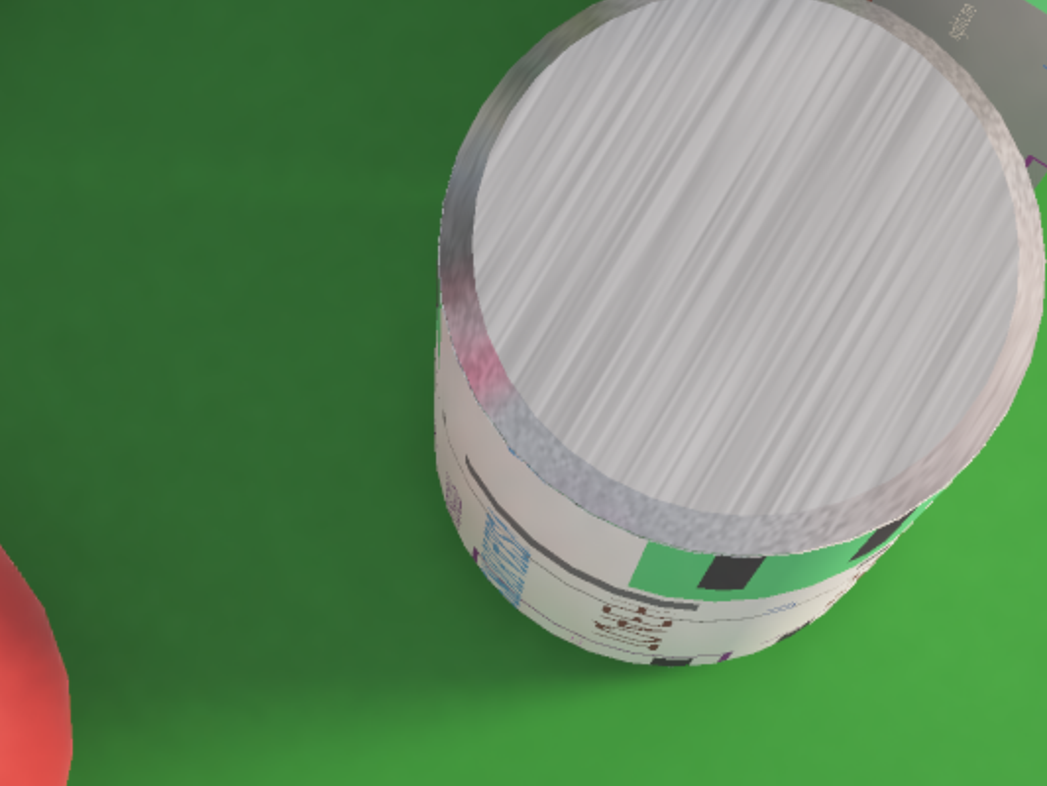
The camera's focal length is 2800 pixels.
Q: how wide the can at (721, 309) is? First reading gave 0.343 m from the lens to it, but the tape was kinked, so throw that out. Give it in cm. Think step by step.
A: Depth ≈ 33.9 cm
Opposite edges: (489, 99), (921, 511)
Size in the image = √((921 - 489)² + (511 - 99)²) = 597 px
Physical size = depth × size in the image / focal length = 33.9 × 597 / 2800 = 7.2 cm
